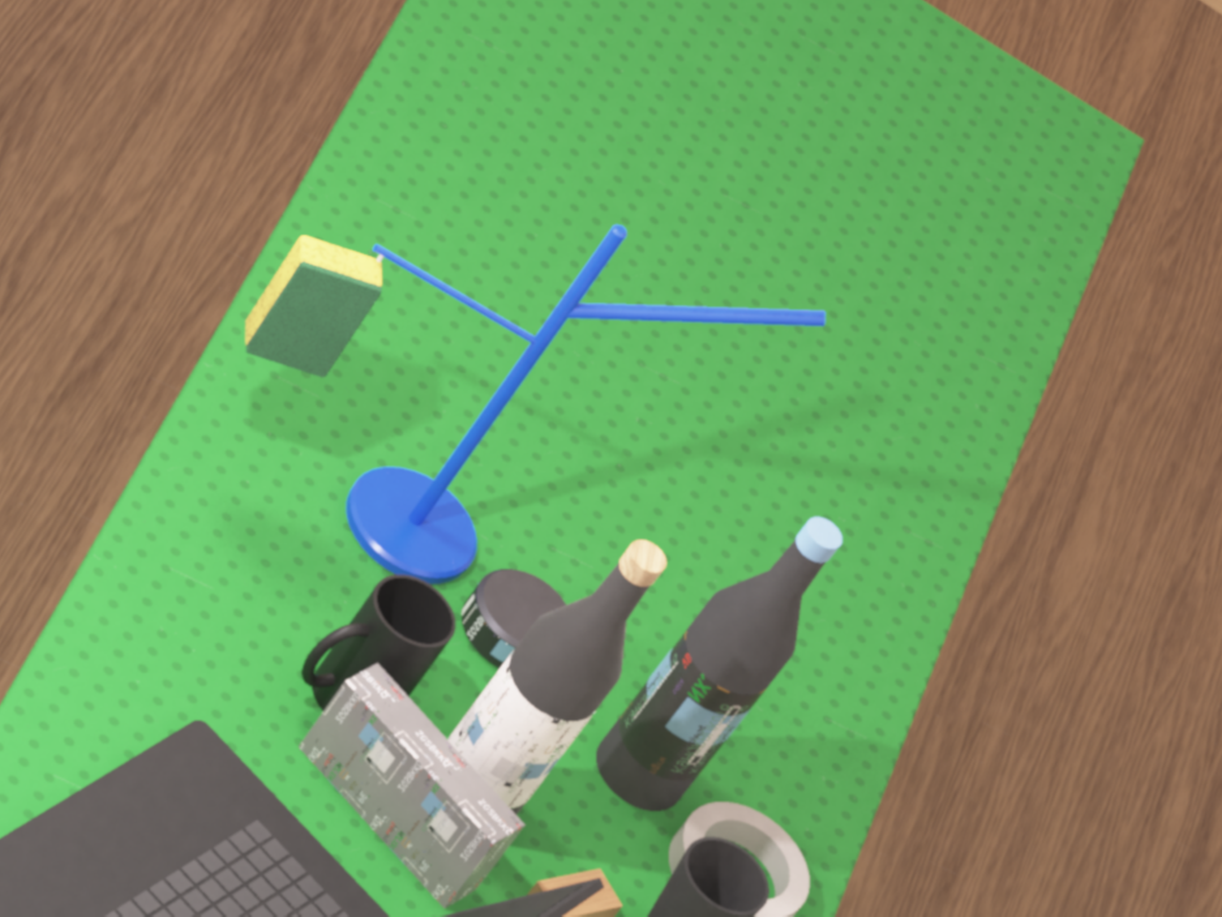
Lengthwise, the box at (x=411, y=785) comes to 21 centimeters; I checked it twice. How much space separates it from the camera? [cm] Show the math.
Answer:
Physical size ≈ 21.0 cm (given)
Endpoints: (332, 699), (488, 871)
Size in the image = √((488 - 332)² + (871 - 699)²) = 232 px
Focal length ≈ 6530 px
Distance from the camera = focal length · physical size / size in the image = 6530 · 21.0 / 232 = 591.1 cm
